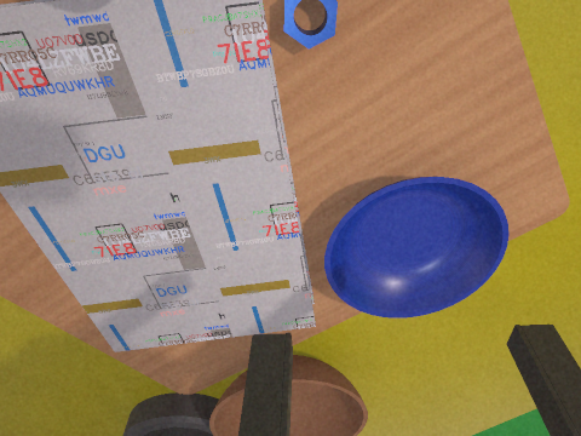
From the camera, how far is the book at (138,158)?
16.5 centimeters.
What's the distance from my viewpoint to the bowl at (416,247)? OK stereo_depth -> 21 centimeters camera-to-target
21 centimeters.
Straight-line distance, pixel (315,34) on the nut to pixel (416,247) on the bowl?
12.6 centimeters.
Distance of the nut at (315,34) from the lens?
14.2 centimeters.
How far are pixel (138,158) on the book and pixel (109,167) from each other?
1.3 centimeters.
